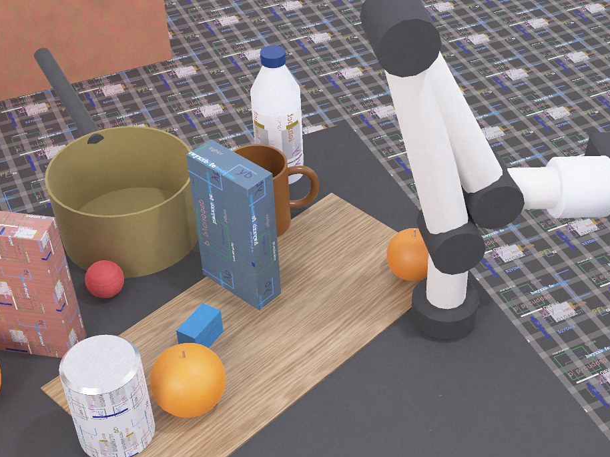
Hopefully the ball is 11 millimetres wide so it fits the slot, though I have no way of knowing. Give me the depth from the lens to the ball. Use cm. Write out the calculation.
Real size ≈ 4.2 cm
Edges: (85, 279), (123, 279)
Size in pixels = 123 - 85 = 38 px
Focal length ≈ 1040 px
Depth = focal length · real size / size in pixels = 1040 · 4.2 / 38 = 114.9 cm
